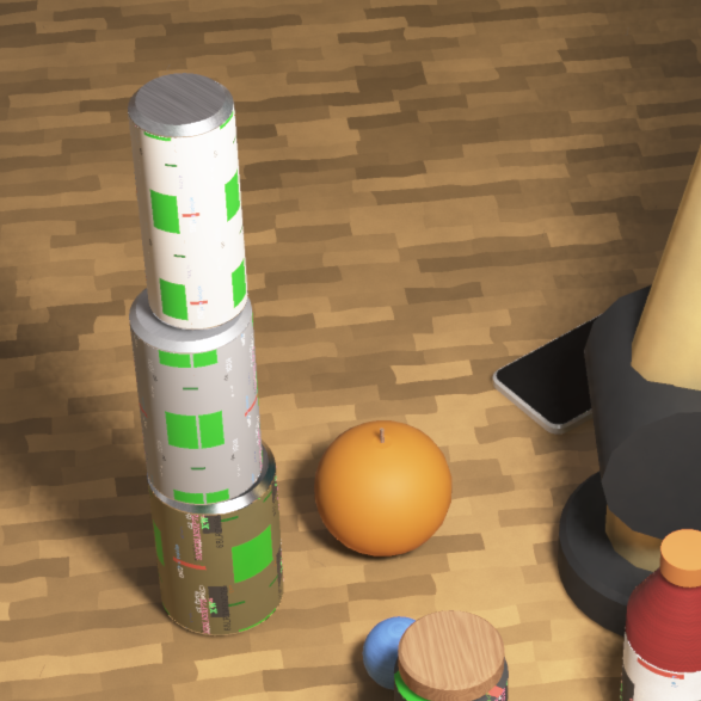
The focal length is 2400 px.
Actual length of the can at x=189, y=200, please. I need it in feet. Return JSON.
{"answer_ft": 0.5}
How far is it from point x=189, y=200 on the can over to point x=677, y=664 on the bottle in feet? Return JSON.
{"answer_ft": 1.2}
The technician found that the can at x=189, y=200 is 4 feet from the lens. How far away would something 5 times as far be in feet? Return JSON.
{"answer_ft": 20}
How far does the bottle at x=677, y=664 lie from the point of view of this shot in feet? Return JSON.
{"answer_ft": 4.2}
